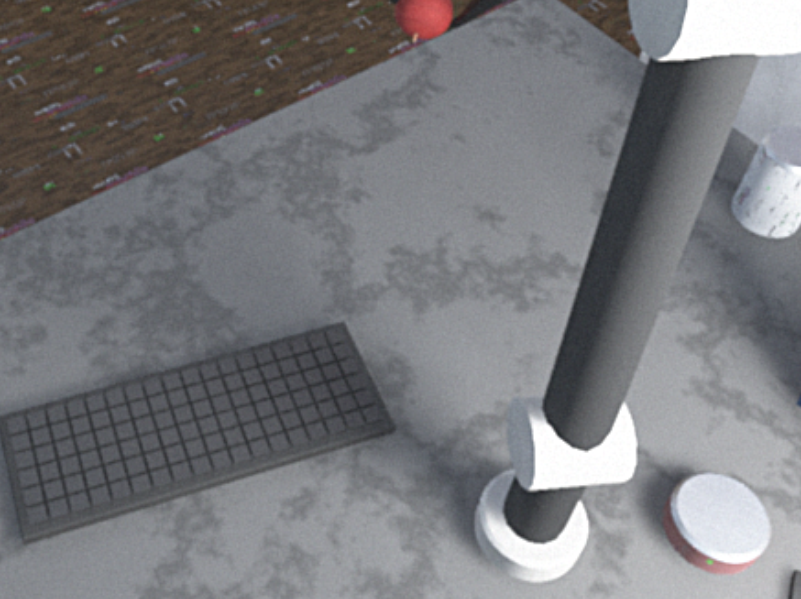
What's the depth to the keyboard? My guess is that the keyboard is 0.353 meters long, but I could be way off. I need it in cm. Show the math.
Actual span ~ 35.6 cm
Endpoints: (10, 481), (369, 372)
Span in the image = sqrt((369 - 10)**2 + (481 - 372)**2) = 375 px
Focal length ~ 1100 px
Depth = focal length * actual span / span in the image = 1100 * 35.6 / 375 = 104.4 cm
